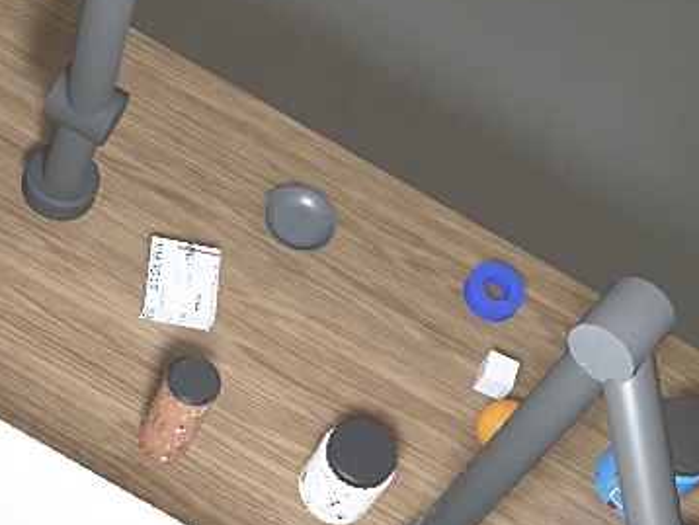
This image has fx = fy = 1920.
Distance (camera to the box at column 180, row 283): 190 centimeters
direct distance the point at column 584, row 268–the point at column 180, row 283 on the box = 135 centimeters.
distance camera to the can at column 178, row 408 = 173 centimeters.
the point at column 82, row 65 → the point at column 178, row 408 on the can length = 32 centimeters.
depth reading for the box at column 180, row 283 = 190 centimeters.
